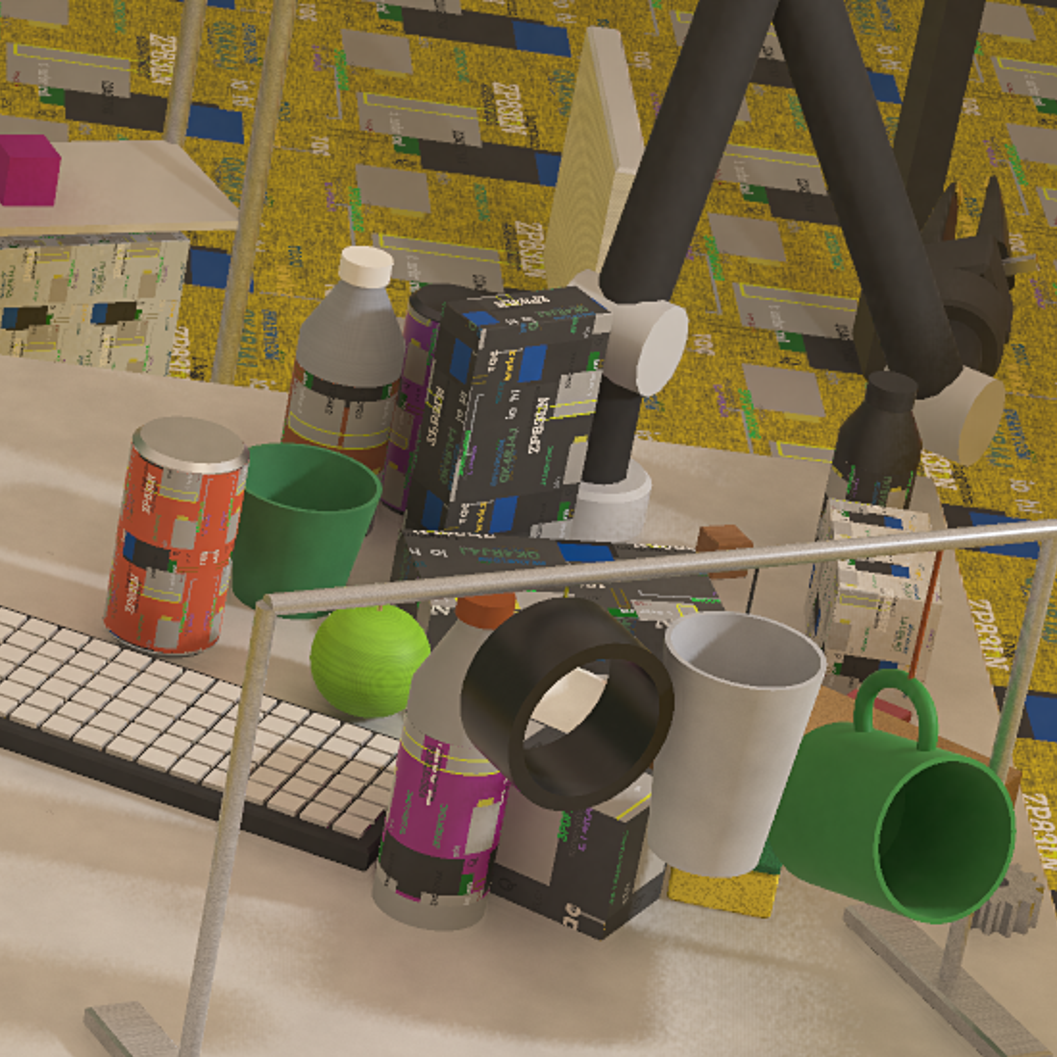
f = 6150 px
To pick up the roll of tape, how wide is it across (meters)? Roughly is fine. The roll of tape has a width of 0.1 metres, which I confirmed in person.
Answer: 0.1
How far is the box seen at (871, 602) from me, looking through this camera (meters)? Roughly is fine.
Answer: 3.3
